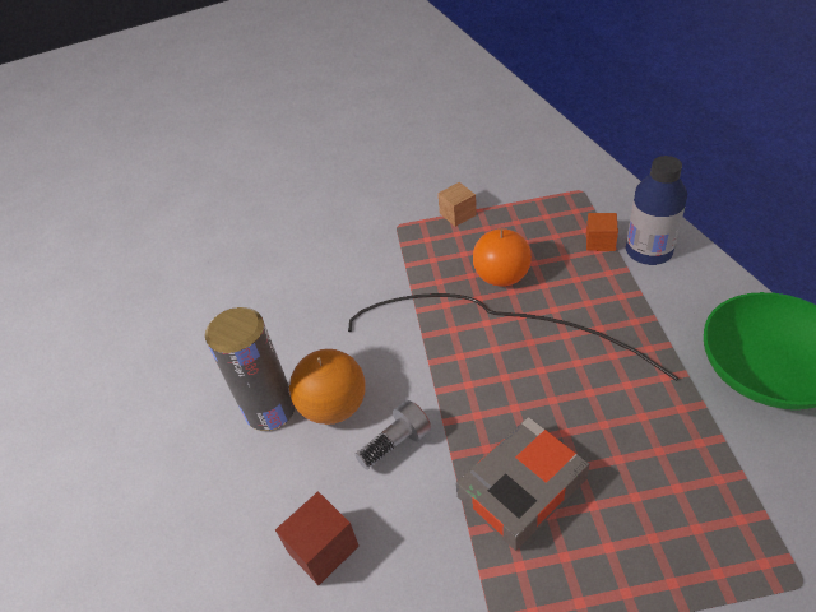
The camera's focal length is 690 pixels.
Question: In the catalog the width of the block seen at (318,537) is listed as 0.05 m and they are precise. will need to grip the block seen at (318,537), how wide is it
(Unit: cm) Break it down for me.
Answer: Physical size ≈ 5.0 cm, as given
No estimate is needed, so the answer is 5.0 cm.
